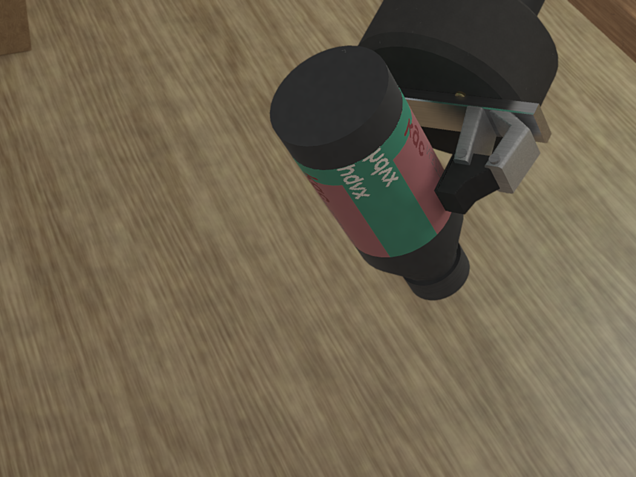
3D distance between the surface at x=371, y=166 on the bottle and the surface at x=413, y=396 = 1.34 meters
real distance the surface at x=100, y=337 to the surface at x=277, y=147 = 0.58 meters
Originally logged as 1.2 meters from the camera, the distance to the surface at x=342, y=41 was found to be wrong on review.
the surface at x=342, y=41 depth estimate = 2.53 meters
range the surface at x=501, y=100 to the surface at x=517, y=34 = 0.03 meters
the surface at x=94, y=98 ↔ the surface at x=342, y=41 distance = 0.56 meters
